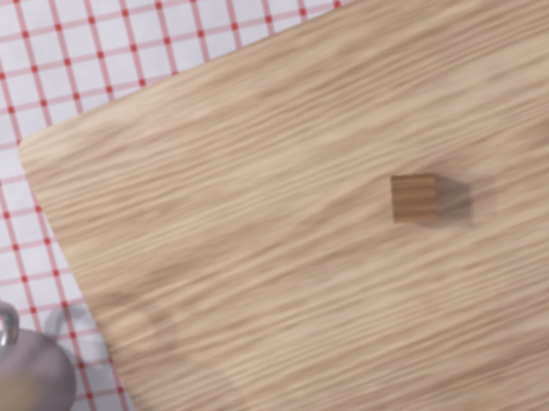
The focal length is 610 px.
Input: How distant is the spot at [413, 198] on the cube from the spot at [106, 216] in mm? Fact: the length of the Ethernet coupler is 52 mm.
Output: 217 mm
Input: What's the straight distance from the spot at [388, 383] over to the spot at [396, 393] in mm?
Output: 10 mm
